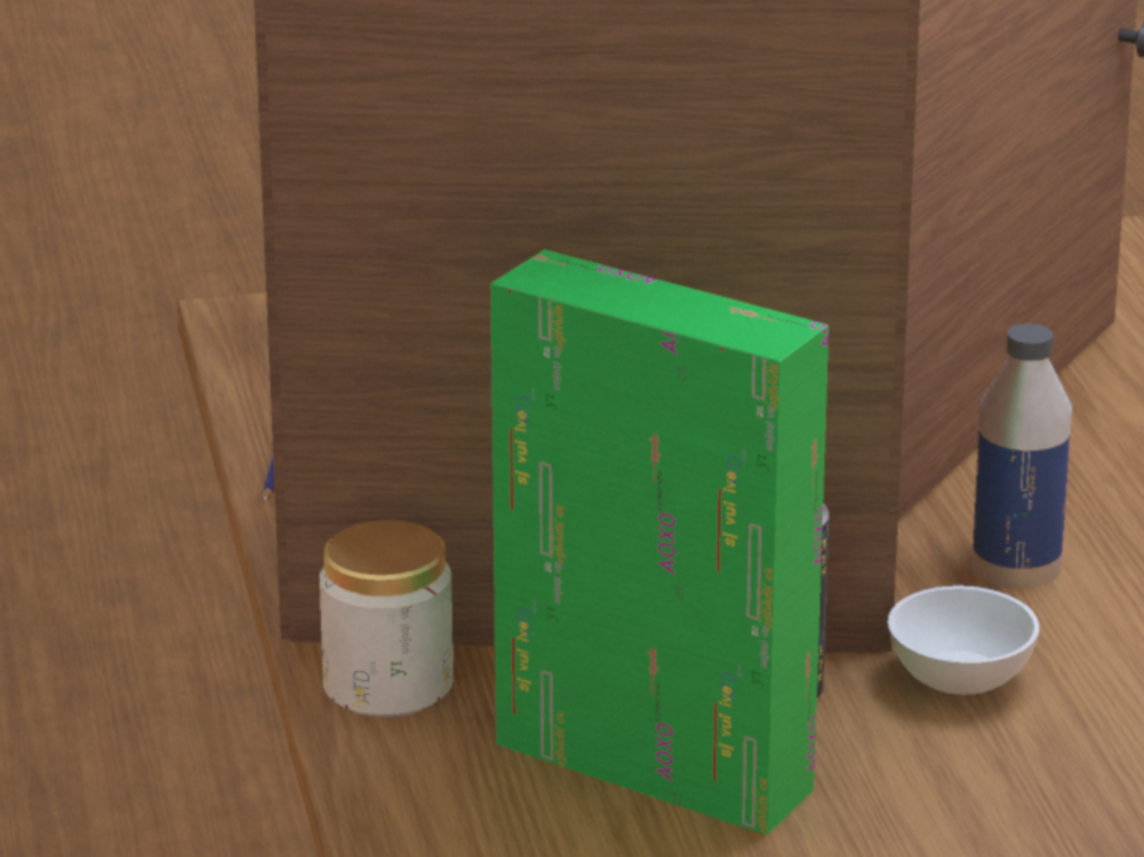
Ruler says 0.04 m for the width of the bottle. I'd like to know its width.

0.04 m

